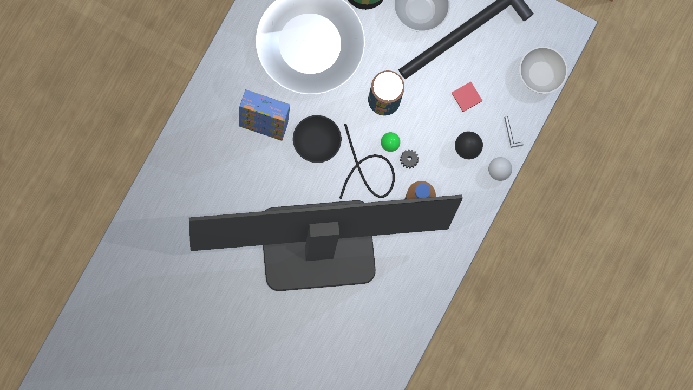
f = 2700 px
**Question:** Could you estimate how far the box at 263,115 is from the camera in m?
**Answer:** Roughly 5.27m.

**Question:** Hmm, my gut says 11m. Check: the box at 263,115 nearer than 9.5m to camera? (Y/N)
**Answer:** Y.

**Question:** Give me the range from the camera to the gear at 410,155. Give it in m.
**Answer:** Roughly 5.43m.

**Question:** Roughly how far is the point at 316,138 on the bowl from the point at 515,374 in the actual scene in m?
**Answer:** Roughly 0.95m.

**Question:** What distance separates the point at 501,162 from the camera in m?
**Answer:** Roughly 5.41m.

